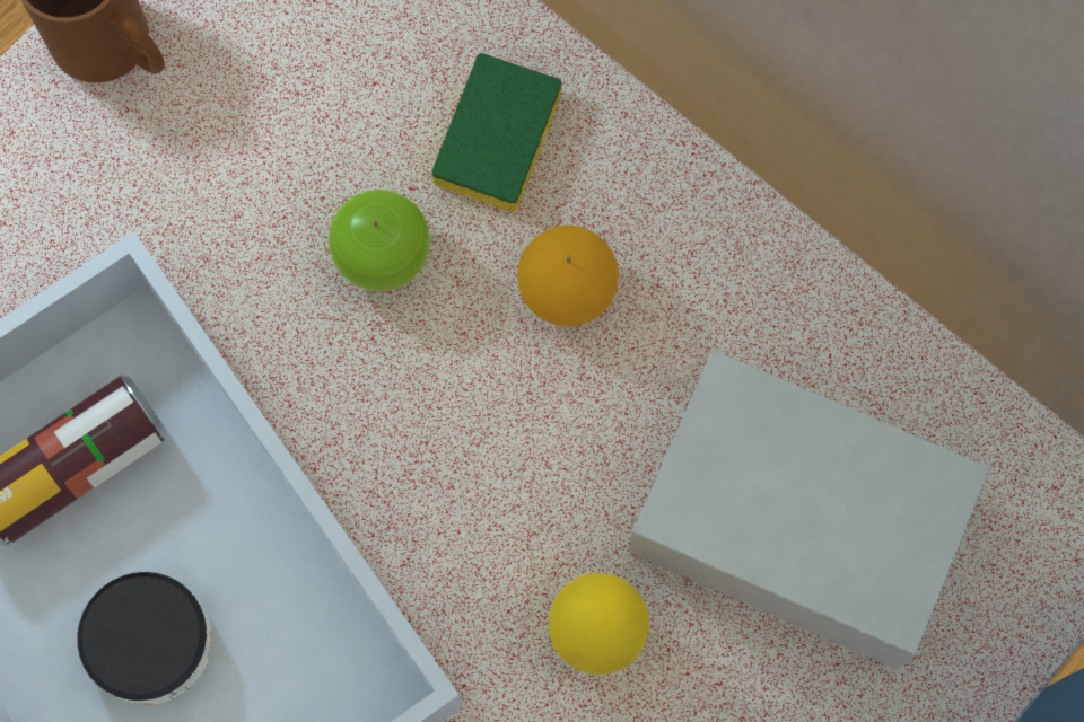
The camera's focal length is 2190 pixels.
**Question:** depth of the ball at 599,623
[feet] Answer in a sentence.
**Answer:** I'd say 4.6 ft.

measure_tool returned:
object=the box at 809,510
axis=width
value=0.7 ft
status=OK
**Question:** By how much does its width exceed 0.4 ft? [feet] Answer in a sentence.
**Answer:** That comes to 0.3 ft.

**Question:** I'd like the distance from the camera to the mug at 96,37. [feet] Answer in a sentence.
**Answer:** It's 5.4 ft away.

